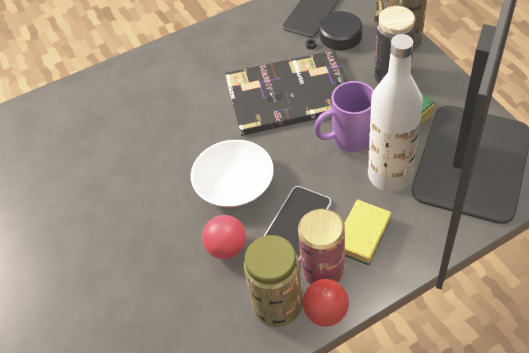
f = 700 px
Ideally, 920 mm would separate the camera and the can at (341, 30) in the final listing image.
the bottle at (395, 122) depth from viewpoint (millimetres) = 1017
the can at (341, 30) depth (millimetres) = 1358
